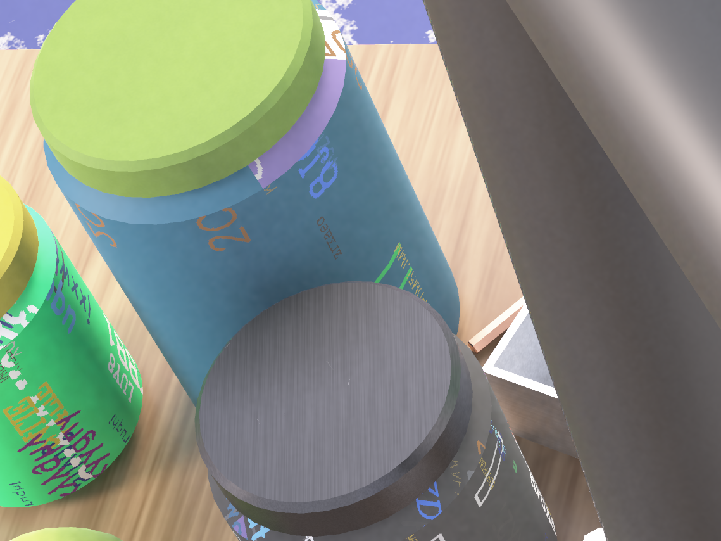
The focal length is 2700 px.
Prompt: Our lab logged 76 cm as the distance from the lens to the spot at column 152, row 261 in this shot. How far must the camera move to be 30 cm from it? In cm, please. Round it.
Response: That comes to 46 cm.

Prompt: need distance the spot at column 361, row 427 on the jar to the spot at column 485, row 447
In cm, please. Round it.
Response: I get 3 cm.

